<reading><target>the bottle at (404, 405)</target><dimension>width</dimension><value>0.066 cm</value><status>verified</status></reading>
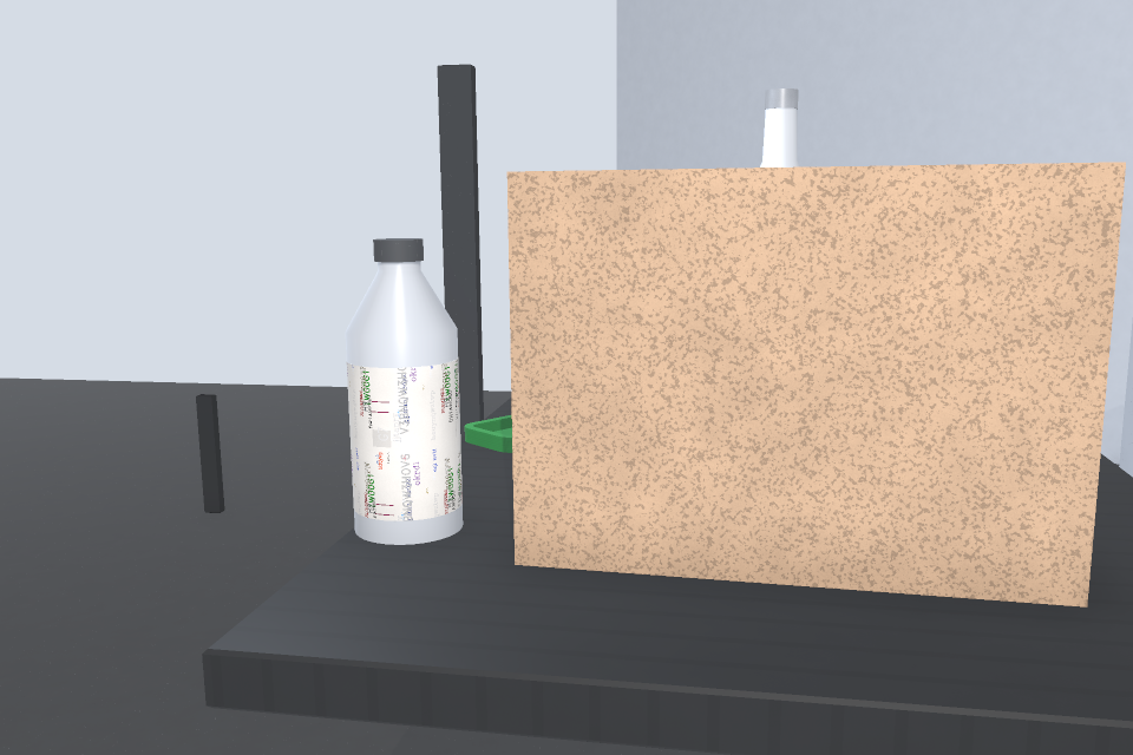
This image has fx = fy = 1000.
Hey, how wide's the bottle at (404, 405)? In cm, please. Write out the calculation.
0.066 cm can't be right, so I'll go by the picture.
Depth ≈ 60.7 cm
Edges: (348, 393), (458, 389)
Size in the image = √((458 - 348)² + (393 - 389)²) = 110 px
Physical size = depth · size in the image / focal length = 60.7 · 110 / 1000 = 6.7 cm
